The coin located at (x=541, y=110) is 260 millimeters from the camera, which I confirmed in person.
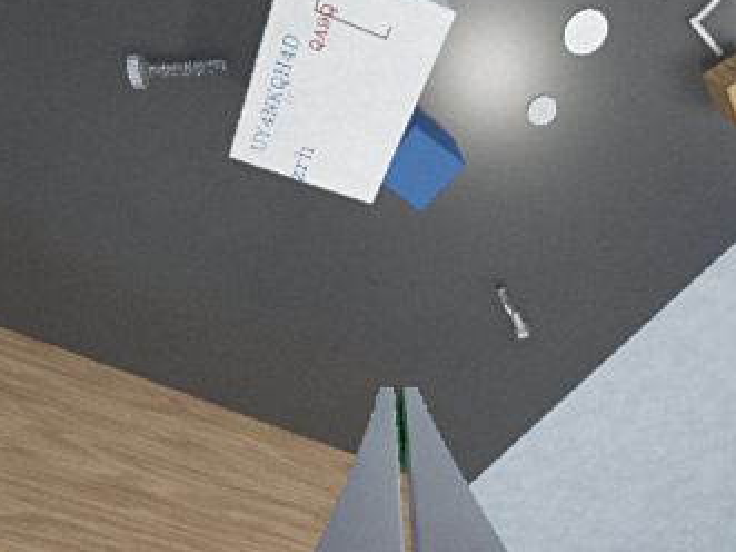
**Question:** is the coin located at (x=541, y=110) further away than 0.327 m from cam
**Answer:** no

